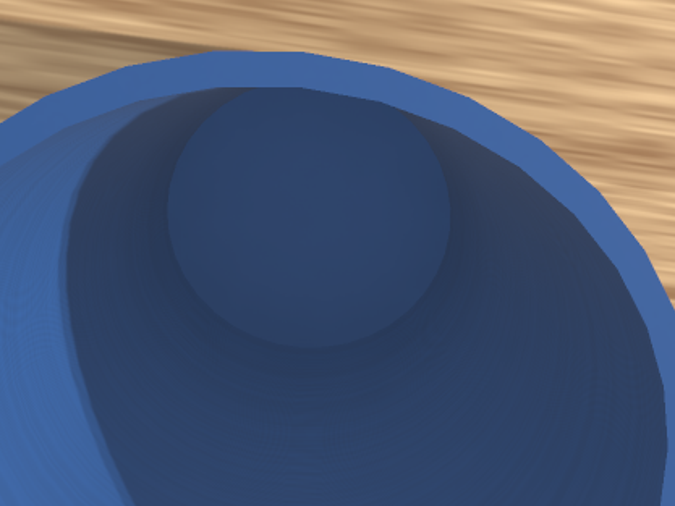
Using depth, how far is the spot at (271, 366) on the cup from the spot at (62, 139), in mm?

93

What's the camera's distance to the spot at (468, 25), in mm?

159

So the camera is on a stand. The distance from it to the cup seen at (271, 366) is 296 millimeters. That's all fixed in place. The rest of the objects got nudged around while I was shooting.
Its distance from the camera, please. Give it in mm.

296

